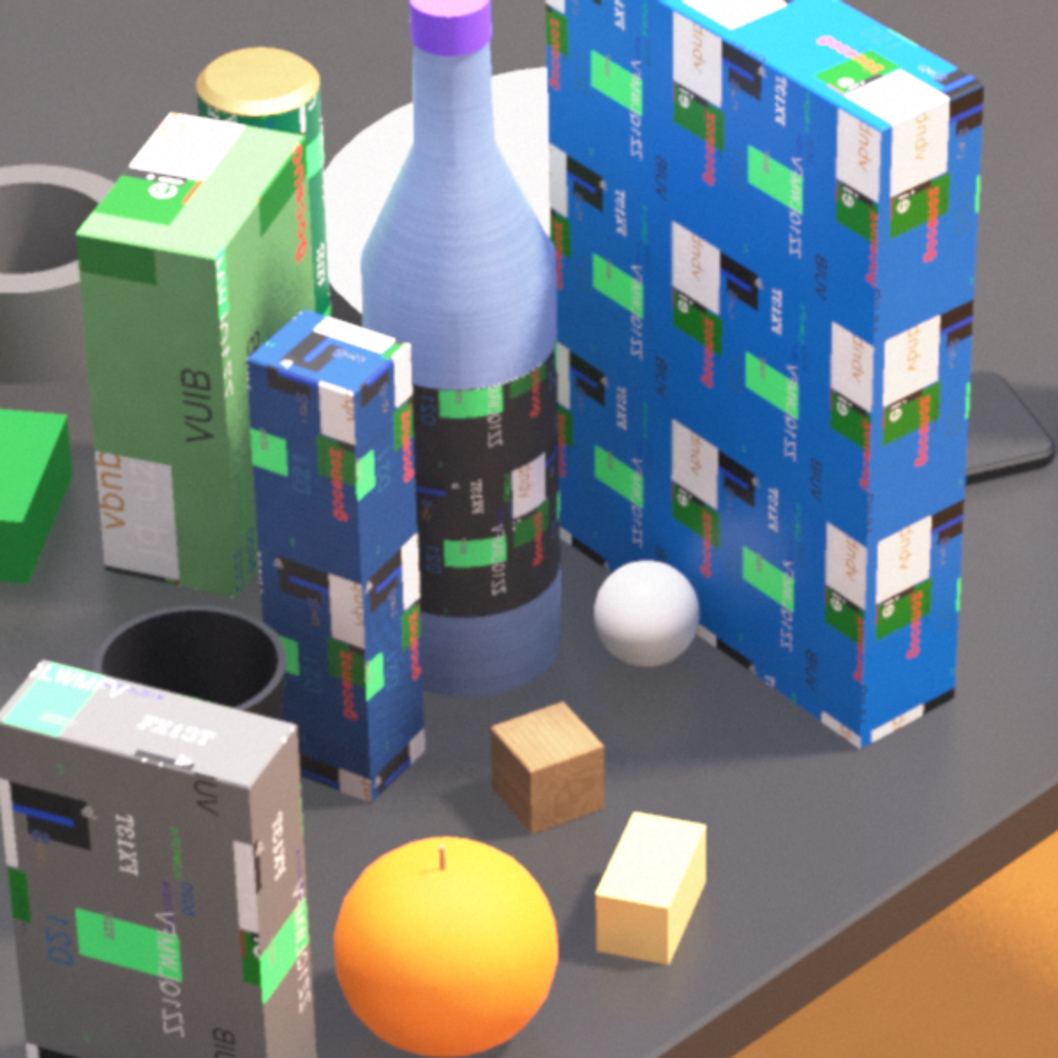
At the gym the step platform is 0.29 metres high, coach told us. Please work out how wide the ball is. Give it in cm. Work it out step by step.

Depth ≈ 197.5 cm
Edge pixels: (595, 613), (697, 613)
Size in the image = 697 - 595 = 102 px
Focal length ≈ 4890 px
Real size = depth * size in the image / focal length = 197.5 * 102 / 4890 = 4.1 cm
